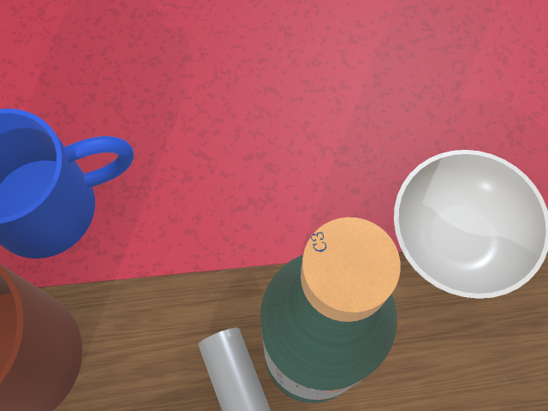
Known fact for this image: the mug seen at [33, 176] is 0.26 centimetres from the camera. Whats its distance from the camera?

Roughly 45.7 centimetres. The 0.26 centimetres figure must have the wrong number or unit.

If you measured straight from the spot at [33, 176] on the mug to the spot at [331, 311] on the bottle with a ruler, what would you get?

roughly 31.6 centimetres

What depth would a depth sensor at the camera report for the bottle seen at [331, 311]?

roughly 20.5 centimetres

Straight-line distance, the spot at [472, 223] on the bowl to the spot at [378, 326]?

roughly 20.9 centimetres

